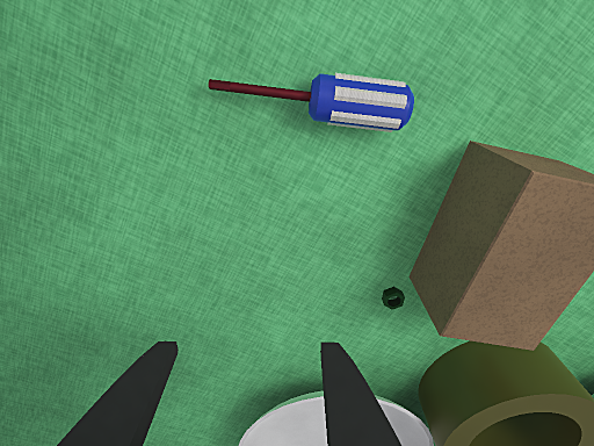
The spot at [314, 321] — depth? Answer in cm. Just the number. 23.6
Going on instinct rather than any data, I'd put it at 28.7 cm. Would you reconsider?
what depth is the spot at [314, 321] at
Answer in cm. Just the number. 23.6
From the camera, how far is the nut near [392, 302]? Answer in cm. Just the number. 22.5
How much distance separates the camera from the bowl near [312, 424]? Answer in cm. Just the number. 28.5
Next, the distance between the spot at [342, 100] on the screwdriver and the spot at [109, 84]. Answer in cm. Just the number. 11.6
